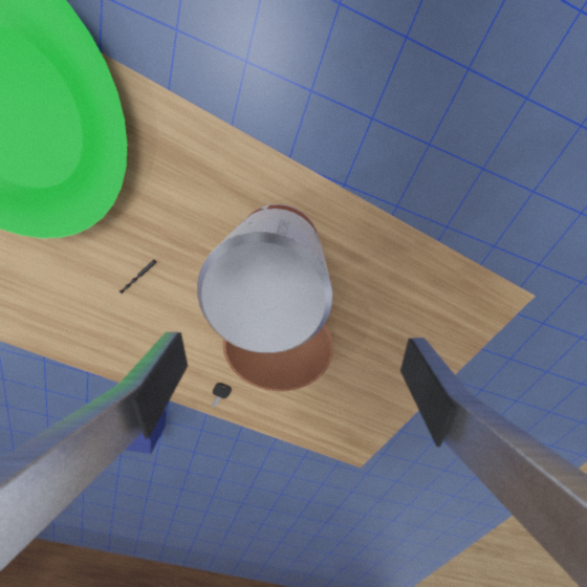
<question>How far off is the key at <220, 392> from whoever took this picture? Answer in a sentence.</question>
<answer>Relative to the camera, the key at <220, 392> sits at a depth of 31.9 centimetres.</answer>
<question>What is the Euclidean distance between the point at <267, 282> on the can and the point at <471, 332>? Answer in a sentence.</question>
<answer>The point at <267, 282> on the can and the point at <471, 332> are 24.6 centimetres apart.</answer>
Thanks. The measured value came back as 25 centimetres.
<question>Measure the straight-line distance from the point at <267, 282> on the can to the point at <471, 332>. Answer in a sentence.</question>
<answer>Between the point at <267, 282> on the can and the point at <471, 332>, the distance is 25 centimetres.</answer>
